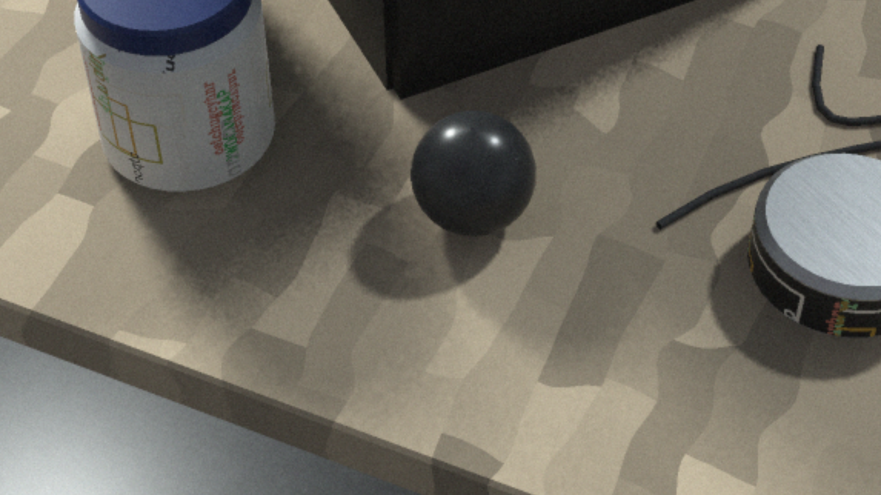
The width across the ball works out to 56 mm.
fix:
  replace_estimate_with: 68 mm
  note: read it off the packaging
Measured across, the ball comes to 68 mm.
